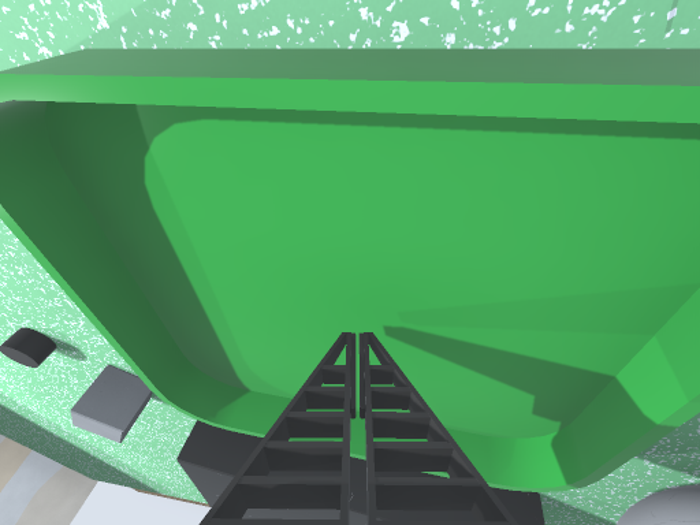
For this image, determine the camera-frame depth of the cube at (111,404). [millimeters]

194mm

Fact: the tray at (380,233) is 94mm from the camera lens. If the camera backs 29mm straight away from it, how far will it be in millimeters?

123mm

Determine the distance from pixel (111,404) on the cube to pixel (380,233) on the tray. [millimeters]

199mm

